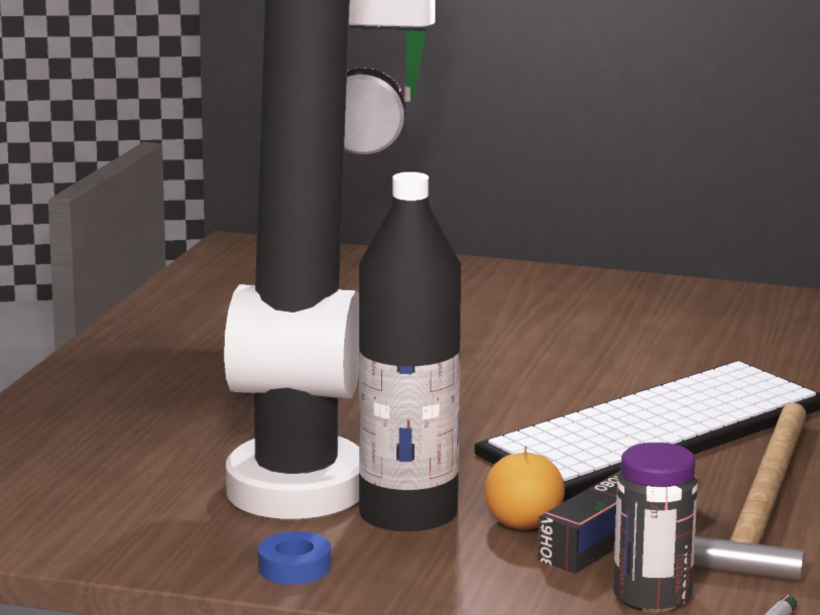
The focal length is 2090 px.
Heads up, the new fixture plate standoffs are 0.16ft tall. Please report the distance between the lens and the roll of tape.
about 5.7ft
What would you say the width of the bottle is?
about 0.3ft
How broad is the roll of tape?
about 0.2ft
